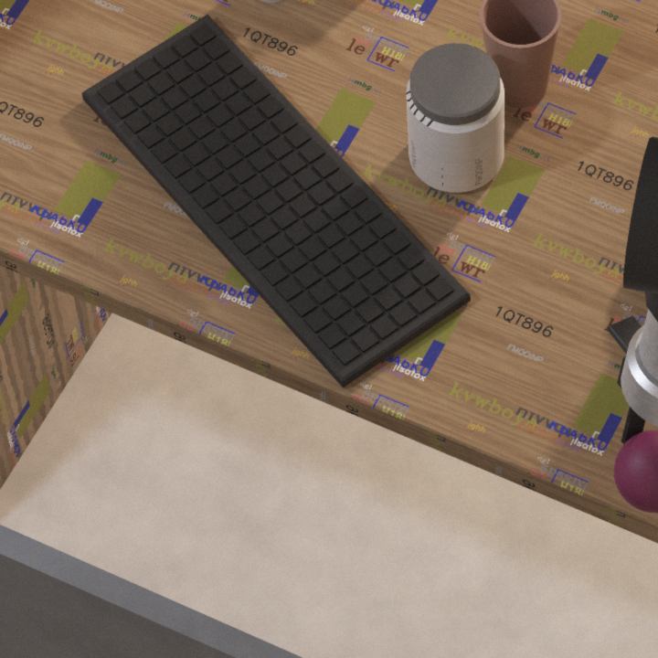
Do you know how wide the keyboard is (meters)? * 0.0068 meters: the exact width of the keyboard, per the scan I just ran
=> Roughly 0.13 meters. The 0.0068 meters figure must have the wrong number or unit.
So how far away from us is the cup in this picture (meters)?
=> 2.75 meters
